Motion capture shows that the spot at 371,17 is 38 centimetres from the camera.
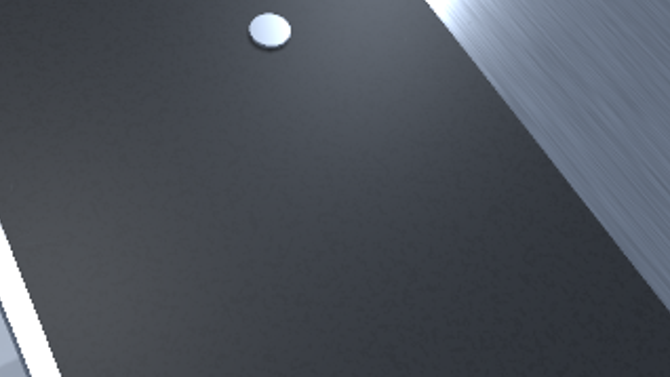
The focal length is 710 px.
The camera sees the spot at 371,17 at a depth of 38 centimetres.
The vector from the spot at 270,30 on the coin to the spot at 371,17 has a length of 5.6 centimetres.
